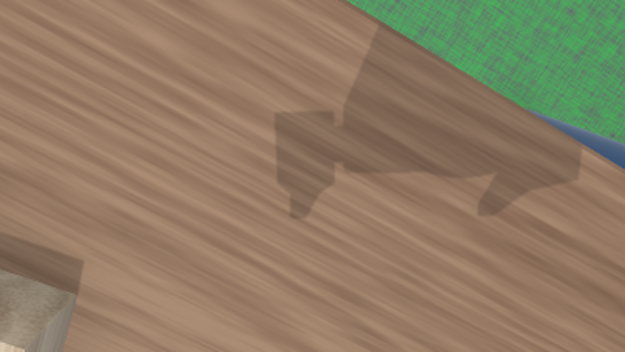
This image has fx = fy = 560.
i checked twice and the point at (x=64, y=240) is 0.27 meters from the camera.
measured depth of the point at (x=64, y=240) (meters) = 0.27
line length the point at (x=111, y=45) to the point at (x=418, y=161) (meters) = 0.14
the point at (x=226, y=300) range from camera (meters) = 0.28
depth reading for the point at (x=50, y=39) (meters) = 0.25
